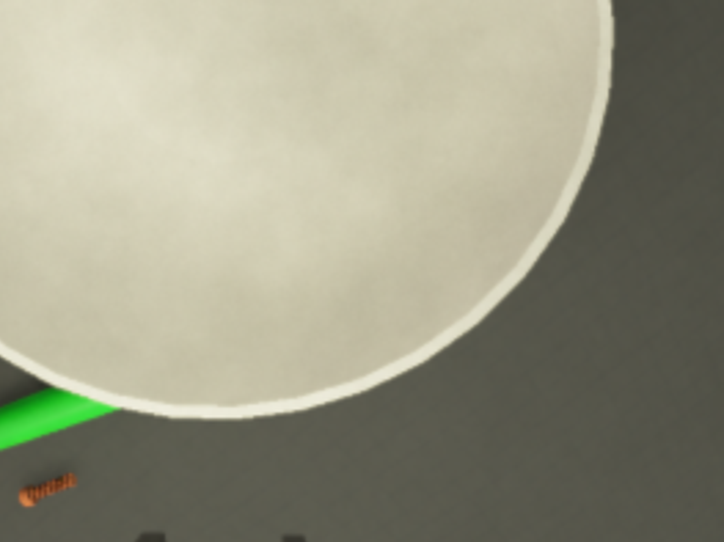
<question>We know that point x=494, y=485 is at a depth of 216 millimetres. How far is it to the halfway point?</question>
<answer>108 millimetres.</answer>
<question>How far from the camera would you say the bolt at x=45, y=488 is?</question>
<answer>188 millimetres.</answer>
